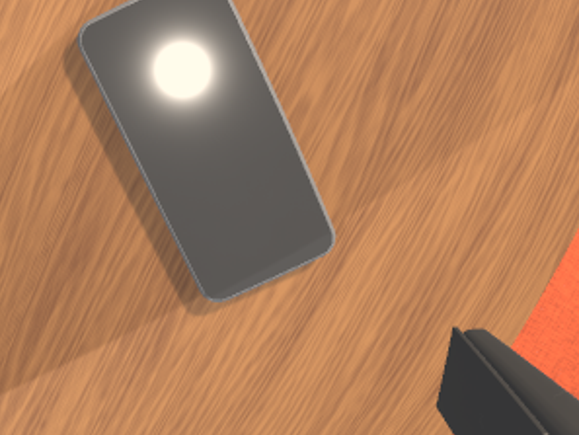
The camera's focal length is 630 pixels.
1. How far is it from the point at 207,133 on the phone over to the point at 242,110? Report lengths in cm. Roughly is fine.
2cm.
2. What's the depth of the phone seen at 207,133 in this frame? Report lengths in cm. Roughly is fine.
29cm.
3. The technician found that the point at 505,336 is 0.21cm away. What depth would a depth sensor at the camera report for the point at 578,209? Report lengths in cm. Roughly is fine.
34cm.
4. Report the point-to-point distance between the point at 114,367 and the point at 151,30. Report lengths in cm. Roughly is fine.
17cm.
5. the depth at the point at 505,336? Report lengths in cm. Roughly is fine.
Roughly 36cm. The 0.21cm figure must have the wrong number or unit.
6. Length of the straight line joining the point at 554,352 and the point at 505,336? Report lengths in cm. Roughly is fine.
111cm.
